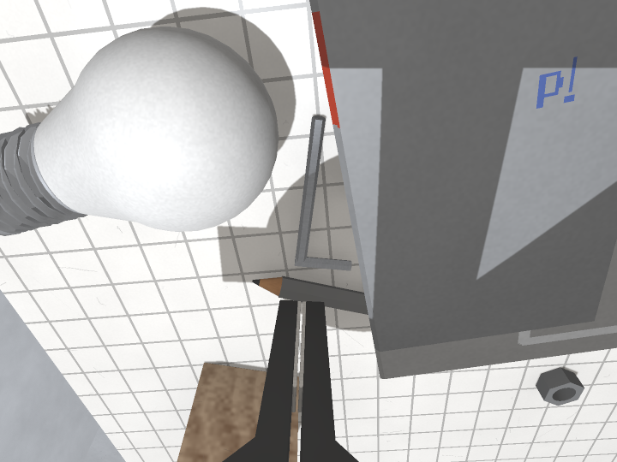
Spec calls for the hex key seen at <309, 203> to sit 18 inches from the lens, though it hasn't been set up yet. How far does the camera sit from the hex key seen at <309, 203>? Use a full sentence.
The z-distance from the camera to the hex key seen at <309, 203> is 5.1 inches.
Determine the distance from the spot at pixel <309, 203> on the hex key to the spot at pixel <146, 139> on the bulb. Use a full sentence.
In the real scene, the spot at pixel <309, 203> on the hex key and the spot at pixel <146, 139> on the bulb are separated by 2.6 inches, point to point.
